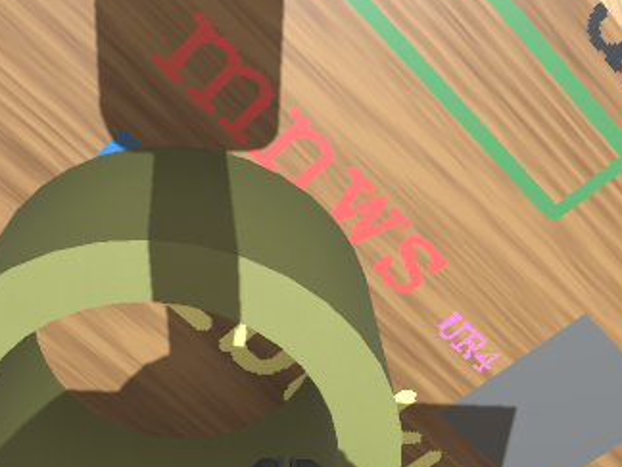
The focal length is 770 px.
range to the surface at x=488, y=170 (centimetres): 18.8
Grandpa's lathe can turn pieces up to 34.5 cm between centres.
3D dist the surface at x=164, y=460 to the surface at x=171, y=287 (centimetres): 8.8
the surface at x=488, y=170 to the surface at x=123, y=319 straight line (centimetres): 9.9
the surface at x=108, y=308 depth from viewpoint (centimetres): 19.9
